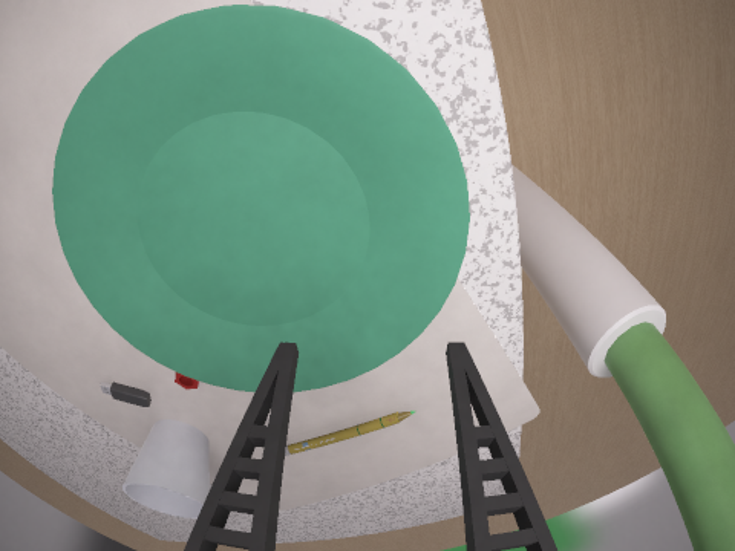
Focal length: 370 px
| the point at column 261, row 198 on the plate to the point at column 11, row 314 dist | 10.7 inches |
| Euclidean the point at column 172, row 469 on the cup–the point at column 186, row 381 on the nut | 3.4 inches |
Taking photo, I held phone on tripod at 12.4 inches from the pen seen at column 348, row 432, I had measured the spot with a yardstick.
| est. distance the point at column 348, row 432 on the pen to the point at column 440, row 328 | 5.5 inches |
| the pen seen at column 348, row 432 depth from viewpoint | 12.4 inches |
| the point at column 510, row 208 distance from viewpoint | 8.1 inches |
